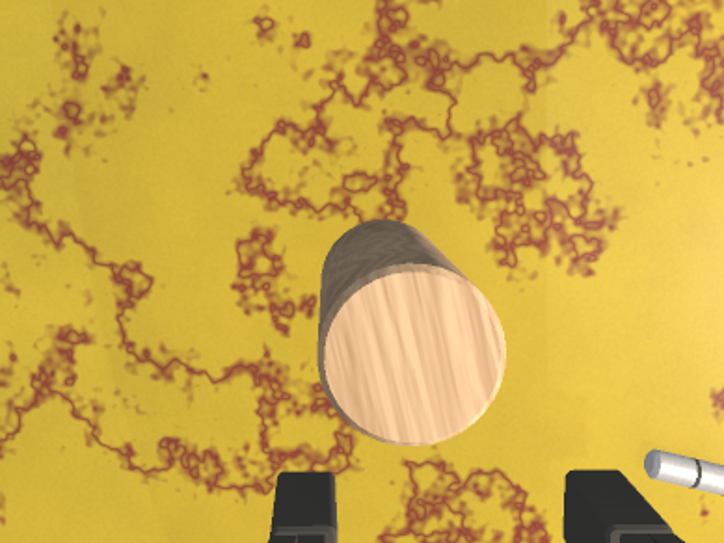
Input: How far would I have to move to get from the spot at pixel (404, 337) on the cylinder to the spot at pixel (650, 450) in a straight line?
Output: Approximately 0.09 m.
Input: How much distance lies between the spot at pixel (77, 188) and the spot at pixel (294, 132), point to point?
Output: 0.049 m
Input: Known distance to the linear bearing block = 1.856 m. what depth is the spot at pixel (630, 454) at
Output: Roughly 0.17 m from the viewpoint.
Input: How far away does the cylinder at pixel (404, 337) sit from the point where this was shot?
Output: That's 0.103 m.
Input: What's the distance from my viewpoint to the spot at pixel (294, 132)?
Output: Depth: 0.153 m.
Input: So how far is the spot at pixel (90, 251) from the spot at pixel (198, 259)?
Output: About 0.024 m apart.
